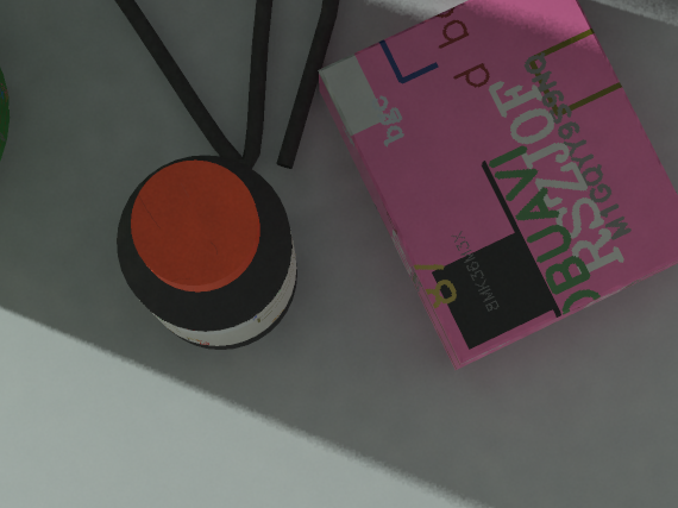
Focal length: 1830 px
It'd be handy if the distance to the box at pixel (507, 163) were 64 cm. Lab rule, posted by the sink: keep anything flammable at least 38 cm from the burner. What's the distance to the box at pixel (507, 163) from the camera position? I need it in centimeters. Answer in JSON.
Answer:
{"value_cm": 50.6}
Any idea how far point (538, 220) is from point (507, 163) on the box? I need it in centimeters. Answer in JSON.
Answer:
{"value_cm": 1.8}
